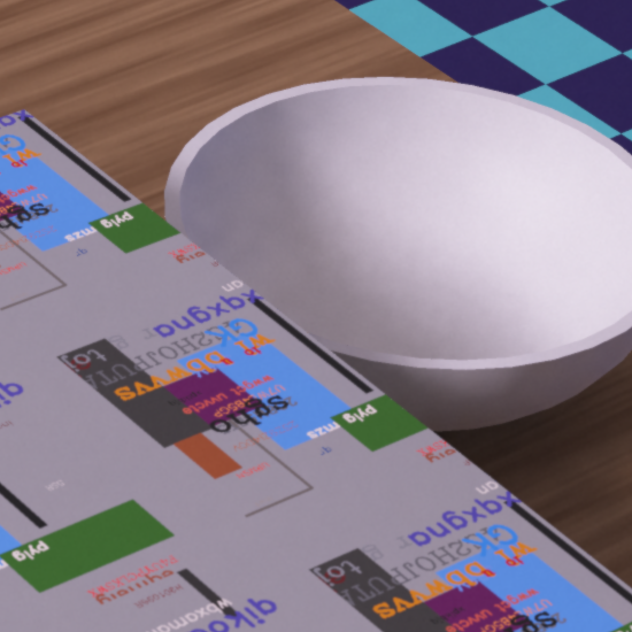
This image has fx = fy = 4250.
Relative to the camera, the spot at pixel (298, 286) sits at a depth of 857 millimeters.
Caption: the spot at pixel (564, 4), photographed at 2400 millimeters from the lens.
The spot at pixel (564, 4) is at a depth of 2400 millimeters.
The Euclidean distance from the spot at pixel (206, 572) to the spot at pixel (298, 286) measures 166 millimeters.
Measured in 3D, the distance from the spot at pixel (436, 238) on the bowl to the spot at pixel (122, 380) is 145 millimeters.
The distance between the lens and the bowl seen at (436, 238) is 882 millimeters.
